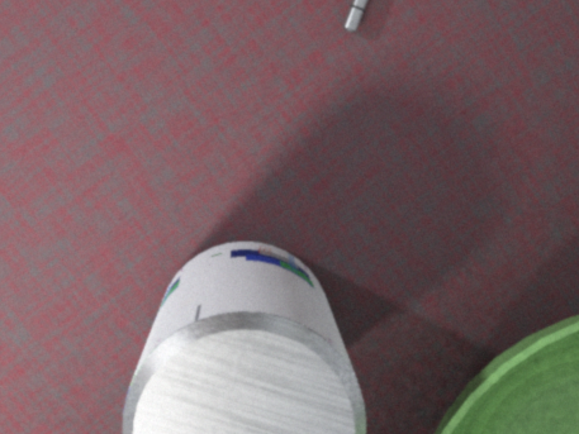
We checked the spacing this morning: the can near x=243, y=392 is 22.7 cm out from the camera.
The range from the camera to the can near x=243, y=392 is 22.7 cm.
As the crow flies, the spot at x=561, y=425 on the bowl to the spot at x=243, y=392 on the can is 19.2 cm.
